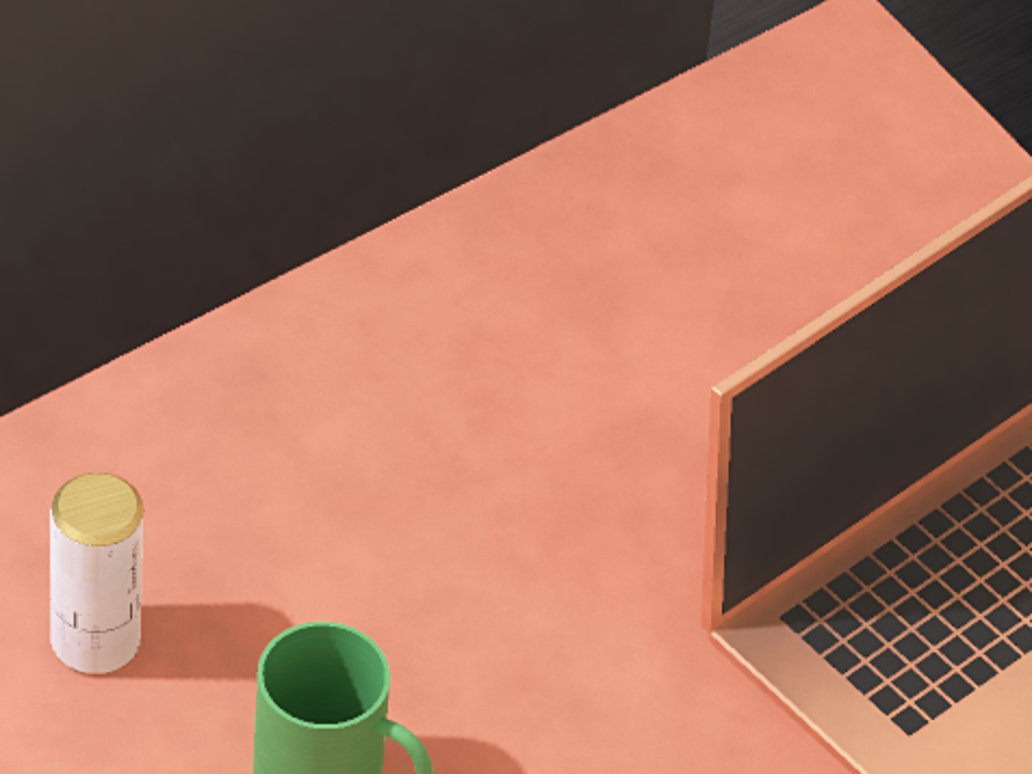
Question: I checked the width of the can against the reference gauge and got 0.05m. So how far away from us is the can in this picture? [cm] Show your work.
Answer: Real size = 5.0 cm (from the question)
Endpoints: (53, 572), (142, 574)
Size in the image = √((142 - 53)² + (574 - 572)²) = 89 px
Focal length ≈ 6010 px
Distance from the camera = focal length × real size / size in the image = 6010 × 5.0 / 89 = 337.6 cm
